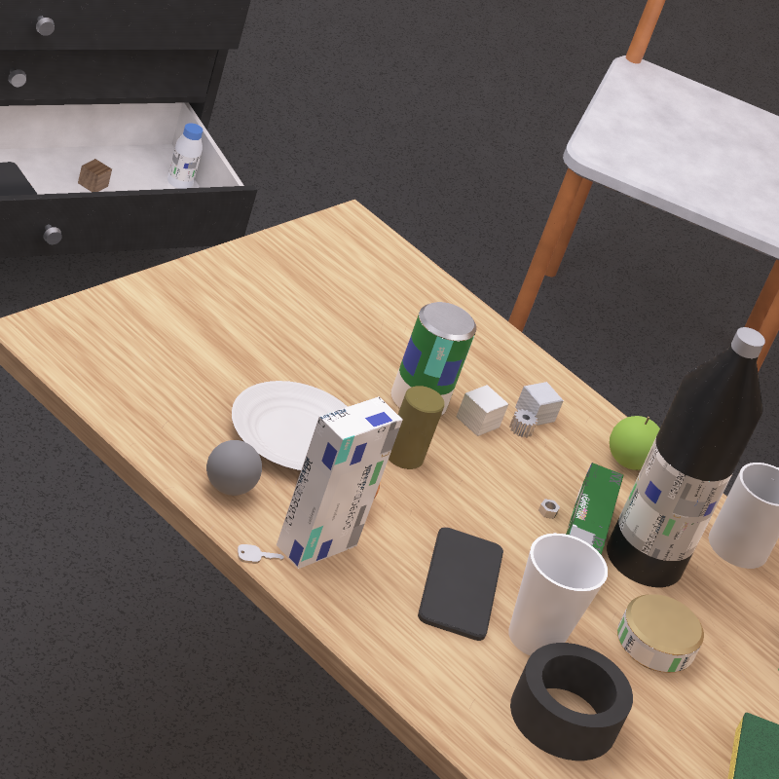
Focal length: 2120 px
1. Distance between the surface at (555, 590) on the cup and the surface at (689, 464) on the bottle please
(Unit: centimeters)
21 cm
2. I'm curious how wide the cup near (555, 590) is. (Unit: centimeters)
7 cm
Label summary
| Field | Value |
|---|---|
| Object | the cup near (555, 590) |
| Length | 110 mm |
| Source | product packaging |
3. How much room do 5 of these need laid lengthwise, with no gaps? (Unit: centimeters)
55 cm
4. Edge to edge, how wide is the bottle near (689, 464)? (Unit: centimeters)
9 cm
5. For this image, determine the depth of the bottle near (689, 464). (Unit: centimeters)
217 cm
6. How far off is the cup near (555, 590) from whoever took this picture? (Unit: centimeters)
206 cm
